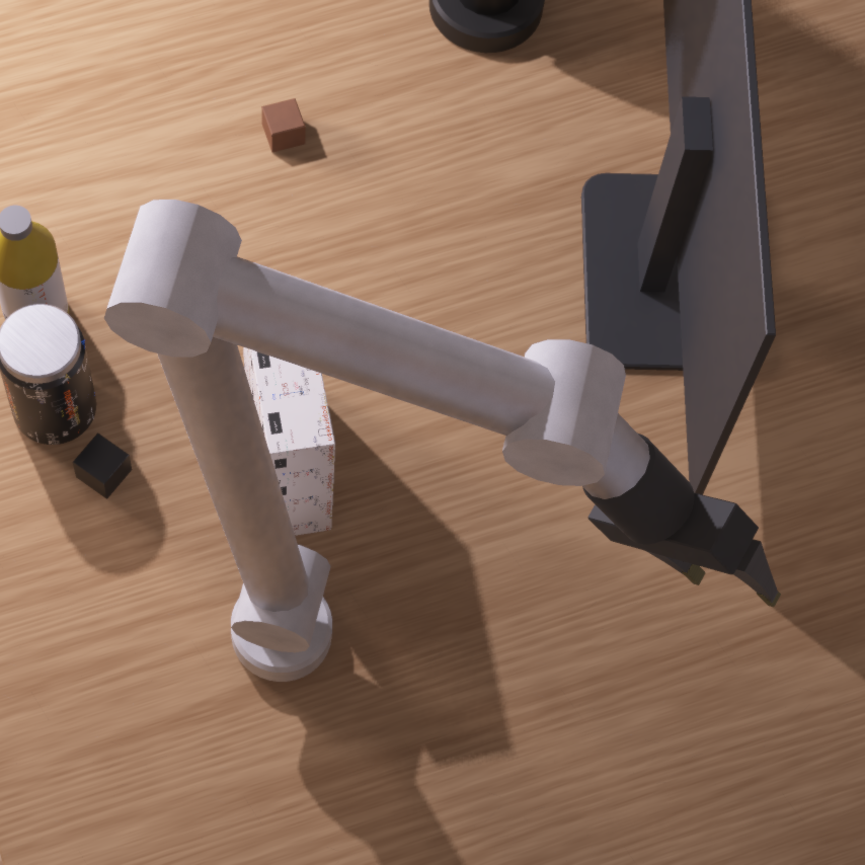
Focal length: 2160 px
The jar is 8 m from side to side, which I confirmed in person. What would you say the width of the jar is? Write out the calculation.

8 m can't be right, so I'll go by the picture.
Distance ~ 197.5 cm
Opposite edges: (3, 382), (89, 365)
Span in the image = sqrt((89 - 3)**2 + (382 - 365)**2) = 88 px
True span = distance * span in the image / focal length = 197.5 * 88 / 2160 = 8.0 cm
